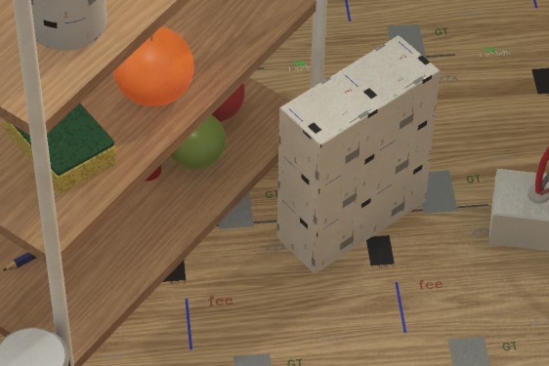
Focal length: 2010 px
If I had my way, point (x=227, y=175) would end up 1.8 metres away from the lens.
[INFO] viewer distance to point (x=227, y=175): 2.2 metres.
